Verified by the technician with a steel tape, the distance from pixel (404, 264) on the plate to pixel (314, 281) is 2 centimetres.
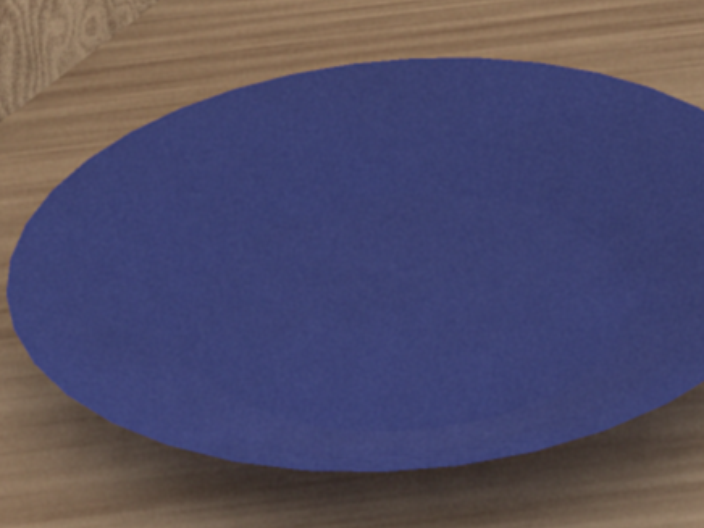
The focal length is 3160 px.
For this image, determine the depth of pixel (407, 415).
62.8 centimetres
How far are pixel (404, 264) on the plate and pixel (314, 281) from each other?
2 centimetres
